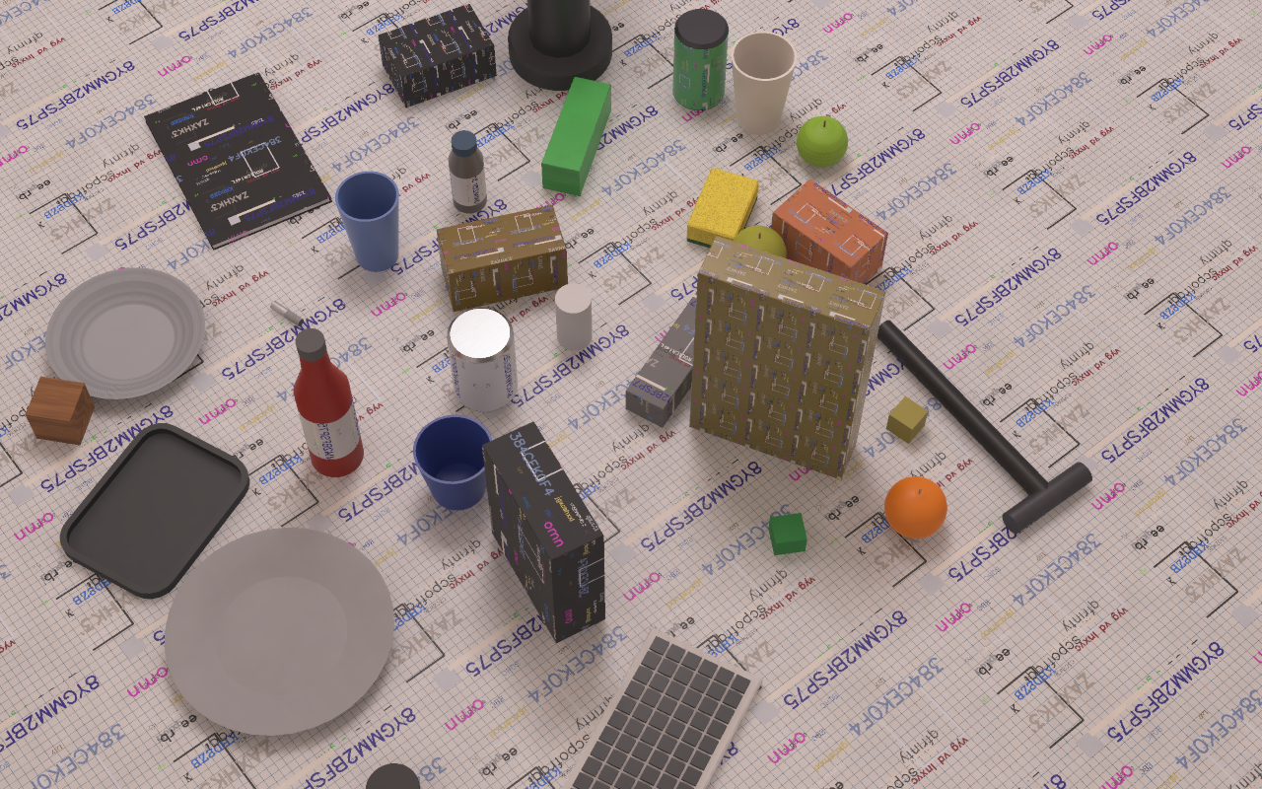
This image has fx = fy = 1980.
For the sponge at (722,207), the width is 0.07 metres.
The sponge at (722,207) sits 2.38 metres from the camera.
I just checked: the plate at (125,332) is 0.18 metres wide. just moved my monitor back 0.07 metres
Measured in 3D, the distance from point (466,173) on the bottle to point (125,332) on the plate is 0.43 metres.
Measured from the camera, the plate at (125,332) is 2.28 metres away.
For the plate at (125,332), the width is 0.18 metres.
